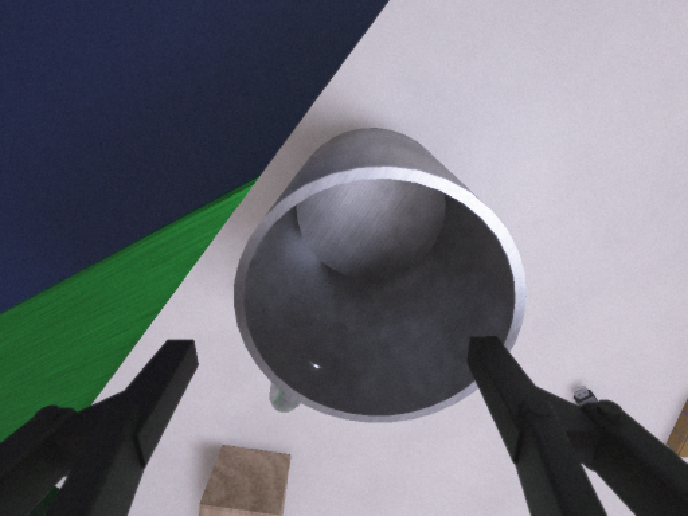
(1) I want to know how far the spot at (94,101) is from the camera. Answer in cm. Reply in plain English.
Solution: Estimated at 102.3 cm.
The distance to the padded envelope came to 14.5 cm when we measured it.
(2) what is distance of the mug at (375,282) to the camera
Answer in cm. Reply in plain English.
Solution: It's about 22.2 cm away.
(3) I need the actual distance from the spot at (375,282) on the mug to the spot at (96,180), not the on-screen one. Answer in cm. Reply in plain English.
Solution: Somewhere around 114.7 cm.
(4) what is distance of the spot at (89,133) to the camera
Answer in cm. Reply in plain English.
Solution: It's 105.5 cm away.
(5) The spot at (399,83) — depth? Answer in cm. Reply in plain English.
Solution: Its depth is about 19.1 cm.
